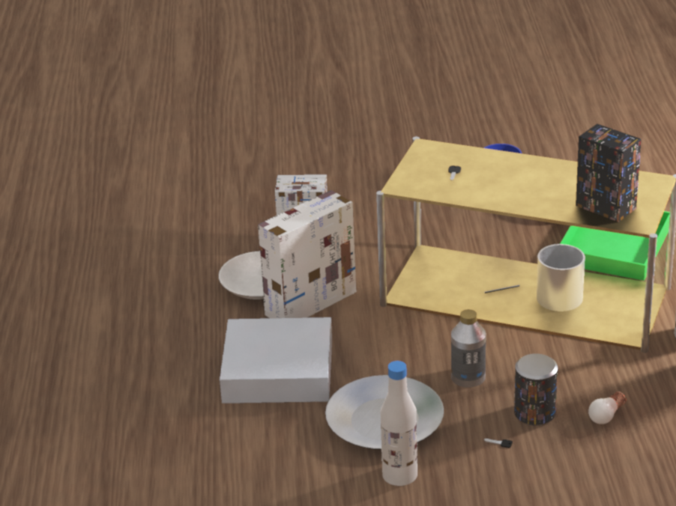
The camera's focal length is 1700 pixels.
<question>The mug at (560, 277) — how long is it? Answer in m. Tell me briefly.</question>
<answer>Roughly 0.13 metres.</answer>
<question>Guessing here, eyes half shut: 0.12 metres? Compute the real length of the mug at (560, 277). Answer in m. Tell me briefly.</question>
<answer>close to 0.13 metres</answer>
